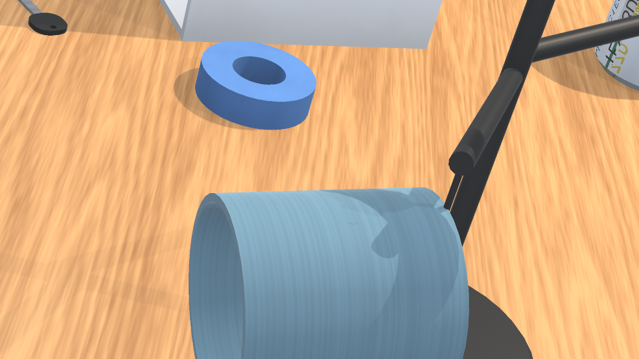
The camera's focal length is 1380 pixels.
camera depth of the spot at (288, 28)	87.7 cm.
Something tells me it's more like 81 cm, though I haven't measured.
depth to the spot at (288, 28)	87.7 cm.
